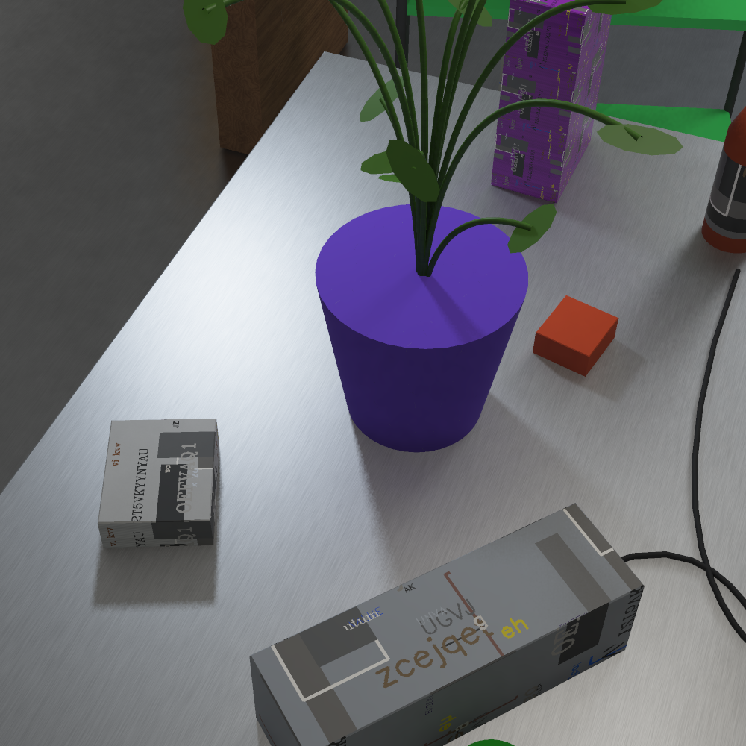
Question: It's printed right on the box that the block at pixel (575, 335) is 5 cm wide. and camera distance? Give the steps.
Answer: Real size = 5.0 cm (your figure)
Endpoints: (545, 321), (605, 348)
Size in the image = √((605 − 545)² + (348 − 321)²) = 66 px
Focal length ≈ 1270 px
Depth = focal length × real size / size in the image = 1270 × 5.0 / 66 = 96.2 cm
